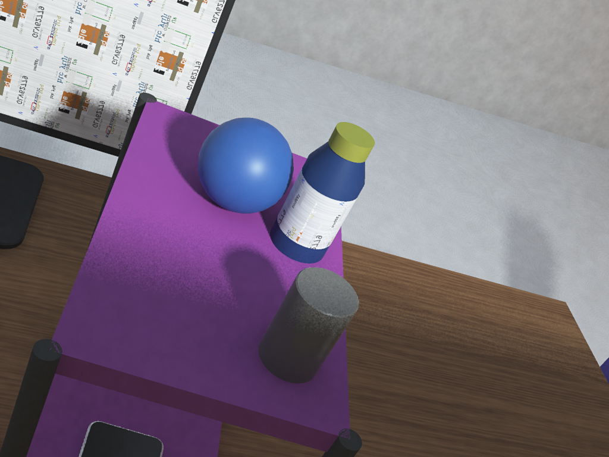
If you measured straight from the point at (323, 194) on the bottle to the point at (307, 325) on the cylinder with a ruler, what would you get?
12.2 centimeters
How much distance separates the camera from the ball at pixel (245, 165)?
53.7 centimeters
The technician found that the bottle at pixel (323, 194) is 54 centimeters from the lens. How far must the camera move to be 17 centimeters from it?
37 centimeters
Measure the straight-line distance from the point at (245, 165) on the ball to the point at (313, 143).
229.1 centimeters
